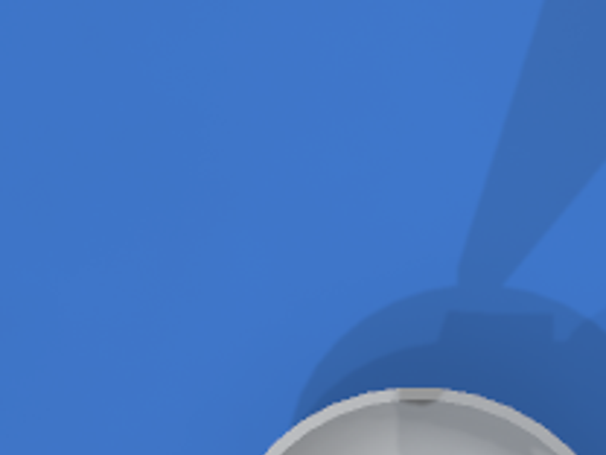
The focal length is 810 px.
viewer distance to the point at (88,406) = 22.6cm
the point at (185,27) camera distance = 21.1cm
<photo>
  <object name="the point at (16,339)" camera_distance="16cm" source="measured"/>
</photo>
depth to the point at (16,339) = 16cm
